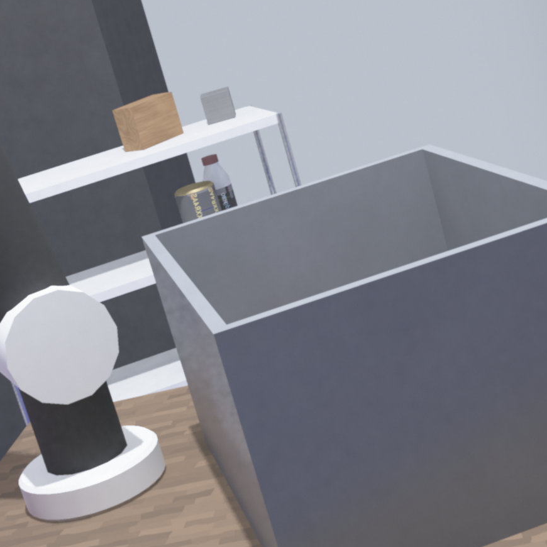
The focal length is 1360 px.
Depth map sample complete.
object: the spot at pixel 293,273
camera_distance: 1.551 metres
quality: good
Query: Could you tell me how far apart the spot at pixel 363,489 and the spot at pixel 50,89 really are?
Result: ~2.703 metres
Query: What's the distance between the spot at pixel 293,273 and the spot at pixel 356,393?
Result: ~0.453 metres
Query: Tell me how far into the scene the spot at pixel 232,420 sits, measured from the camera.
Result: ~1.151 metres
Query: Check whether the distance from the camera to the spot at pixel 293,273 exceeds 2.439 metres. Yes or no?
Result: no
